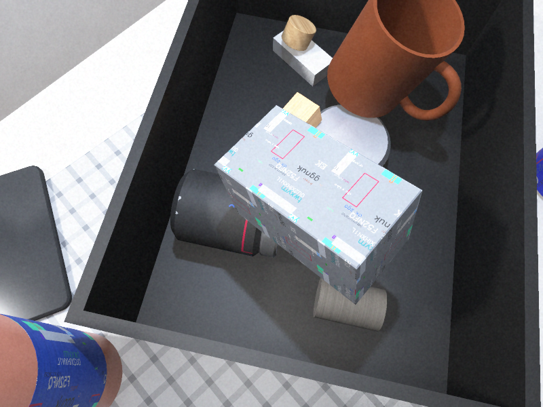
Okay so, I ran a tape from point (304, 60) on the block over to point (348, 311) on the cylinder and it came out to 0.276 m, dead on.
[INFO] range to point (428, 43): 0.39 m
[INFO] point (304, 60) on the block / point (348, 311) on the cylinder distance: 0.276 m
